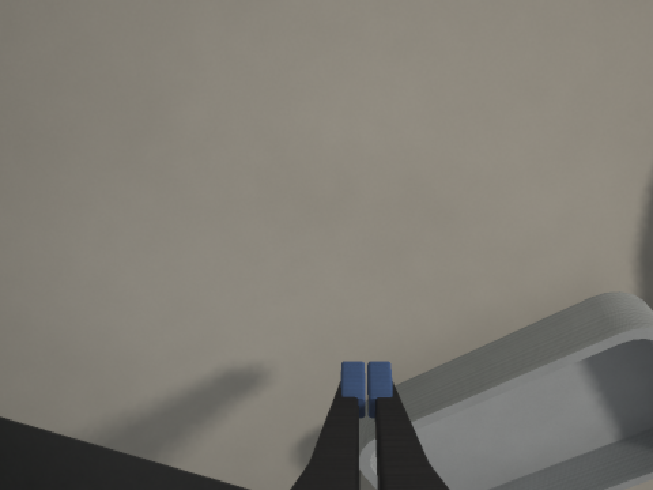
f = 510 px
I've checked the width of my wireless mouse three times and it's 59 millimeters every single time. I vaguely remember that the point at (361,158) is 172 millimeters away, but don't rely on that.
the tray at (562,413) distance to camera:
207 millimeters
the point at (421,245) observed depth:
173 millimeters
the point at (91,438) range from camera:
225 millimeters
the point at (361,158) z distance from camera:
158 millimeters
